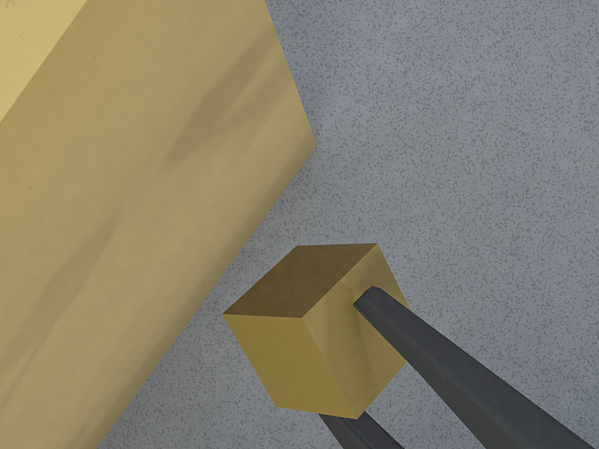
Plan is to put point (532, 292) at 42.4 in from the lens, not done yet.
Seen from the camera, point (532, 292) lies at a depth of 48.2 in.
